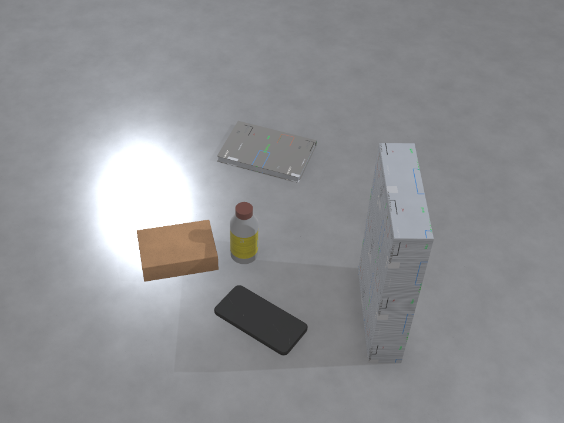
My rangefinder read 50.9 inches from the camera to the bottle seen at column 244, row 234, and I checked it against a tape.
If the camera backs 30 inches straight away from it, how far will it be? It works out to 80.9 inches.
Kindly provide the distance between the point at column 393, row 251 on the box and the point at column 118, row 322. In the real scene, the point at column 393, row 251 on the box and the point at column 118, row 322 are separated by 19 inches, point to point.
